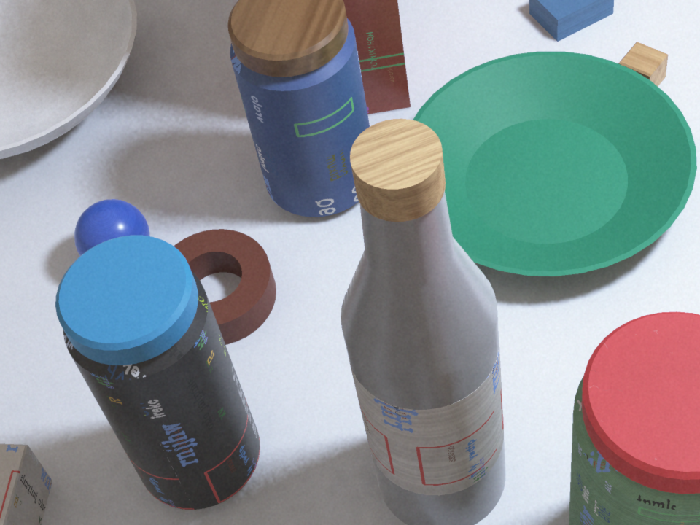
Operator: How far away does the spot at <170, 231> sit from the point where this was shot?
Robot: 0.707 metres.
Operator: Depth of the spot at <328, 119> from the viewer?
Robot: 0.635 metres.
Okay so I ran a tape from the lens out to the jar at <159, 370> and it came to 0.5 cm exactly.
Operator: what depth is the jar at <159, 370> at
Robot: I think there's been a mix-up: it looks like 0.504 metres, not 0.5 cm.
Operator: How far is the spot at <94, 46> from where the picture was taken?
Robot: 0.788 metres.
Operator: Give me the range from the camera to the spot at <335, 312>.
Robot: 0.663 metres.
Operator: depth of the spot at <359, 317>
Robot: 0.473 metres.
